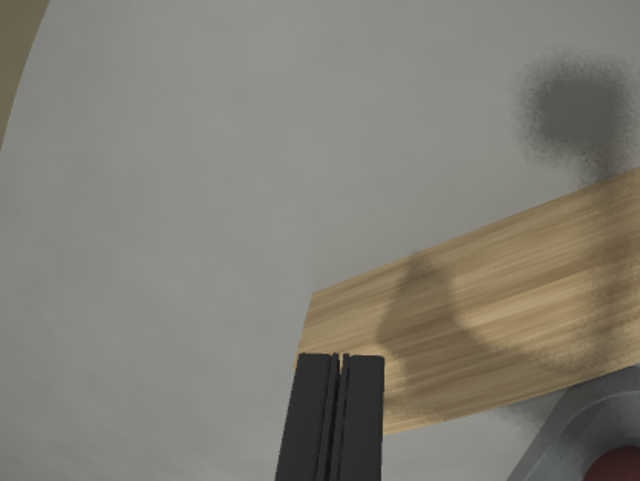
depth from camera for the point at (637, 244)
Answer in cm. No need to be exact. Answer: 12 centimeters
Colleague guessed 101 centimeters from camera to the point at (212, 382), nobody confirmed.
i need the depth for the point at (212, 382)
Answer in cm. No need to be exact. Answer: 26 centimeters
